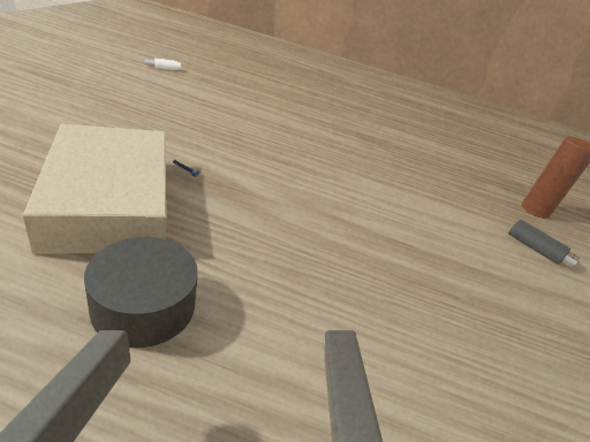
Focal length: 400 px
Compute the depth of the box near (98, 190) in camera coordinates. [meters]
0.217 m from the camera.

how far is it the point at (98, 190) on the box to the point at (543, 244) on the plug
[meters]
I get 0.309 m.

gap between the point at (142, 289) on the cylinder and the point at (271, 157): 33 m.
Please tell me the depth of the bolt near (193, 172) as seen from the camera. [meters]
0.291 m from the camera.

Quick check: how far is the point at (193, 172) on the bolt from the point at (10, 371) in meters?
About 0.167 m, straight-line.

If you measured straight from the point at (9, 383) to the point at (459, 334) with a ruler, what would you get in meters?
roughly 0.215 m

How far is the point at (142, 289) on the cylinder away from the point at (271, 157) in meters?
33 m can't be right. It looks like about 0.194 m.

